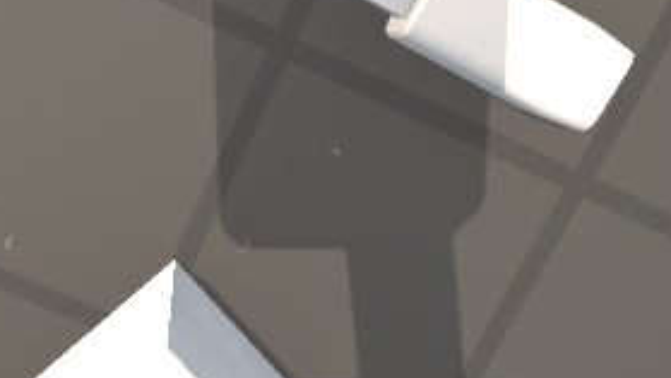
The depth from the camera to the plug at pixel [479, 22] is 11.8 centimetres.
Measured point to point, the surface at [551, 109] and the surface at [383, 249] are 3 centimetres apart.
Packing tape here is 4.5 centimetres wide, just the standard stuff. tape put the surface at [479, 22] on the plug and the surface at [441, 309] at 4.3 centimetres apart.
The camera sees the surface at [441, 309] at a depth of 13.9 centimetres.
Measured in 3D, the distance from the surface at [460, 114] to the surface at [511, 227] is 1.8 centimetres.
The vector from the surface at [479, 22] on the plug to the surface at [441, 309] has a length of 4.3 centimetres.
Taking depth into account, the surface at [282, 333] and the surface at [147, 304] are 2.5 centimetres apart.
